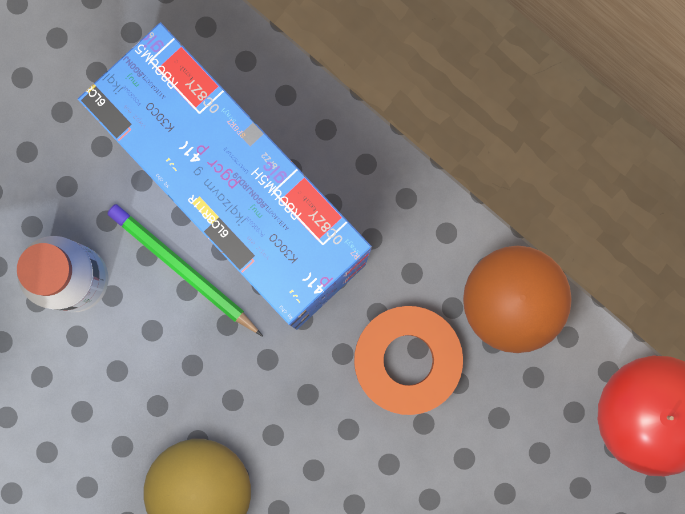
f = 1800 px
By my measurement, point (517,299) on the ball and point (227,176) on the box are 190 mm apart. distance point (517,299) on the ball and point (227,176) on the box 190 mm
